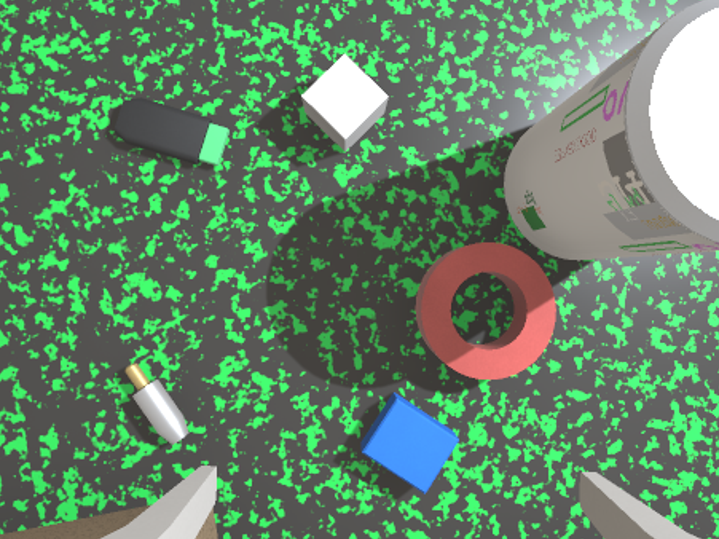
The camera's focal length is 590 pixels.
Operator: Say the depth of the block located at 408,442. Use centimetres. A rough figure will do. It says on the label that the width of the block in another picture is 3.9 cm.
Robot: About 25 cm
